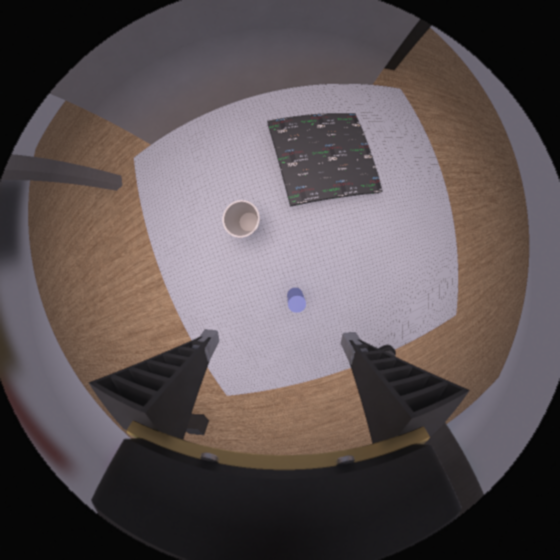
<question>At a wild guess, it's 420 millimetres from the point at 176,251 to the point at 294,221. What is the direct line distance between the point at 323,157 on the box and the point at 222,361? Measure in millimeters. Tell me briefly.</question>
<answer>Close to 643 millimetres.</answer>
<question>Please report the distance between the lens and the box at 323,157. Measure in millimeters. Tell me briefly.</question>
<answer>Around 364 millimetres.</answer>
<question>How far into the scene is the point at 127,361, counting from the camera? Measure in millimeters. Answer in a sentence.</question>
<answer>It's 1378 millimetres away.</answer>
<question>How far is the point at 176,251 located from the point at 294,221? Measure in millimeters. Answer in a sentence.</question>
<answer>My estimate is 325 millimetres.</answer>
